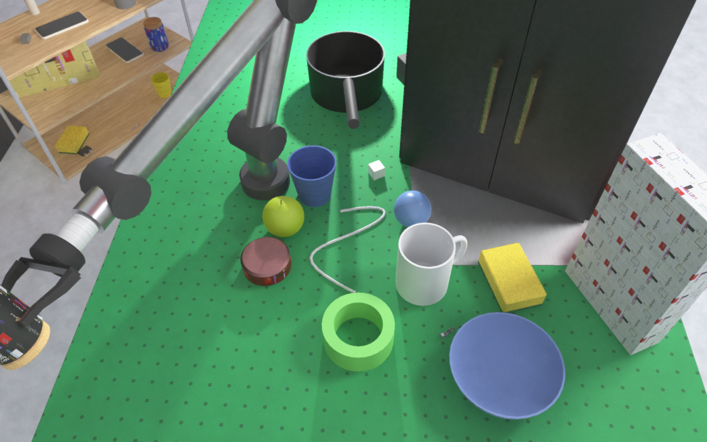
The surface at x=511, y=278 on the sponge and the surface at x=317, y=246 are 34.1 cm apart.
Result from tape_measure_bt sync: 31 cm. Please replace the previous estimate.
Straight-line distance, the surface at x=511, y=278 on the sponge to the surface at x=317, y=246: 31 cm.
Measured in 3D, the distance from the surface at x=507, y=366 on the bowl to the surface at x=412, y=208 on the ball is 27.7 cm.
